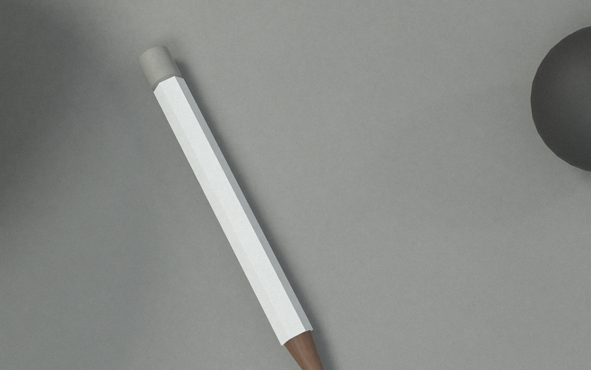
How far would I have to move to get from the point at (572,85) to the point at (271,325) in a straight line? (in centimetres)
About 10.6 centimeters.
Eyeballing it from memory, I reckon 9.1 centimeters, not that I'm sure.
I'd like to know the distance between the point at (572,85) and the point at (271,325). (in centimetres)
About 10.6 centimeters.
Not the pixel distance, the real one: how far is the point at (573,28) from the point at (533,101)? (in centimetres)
About 4.5 centimeters.
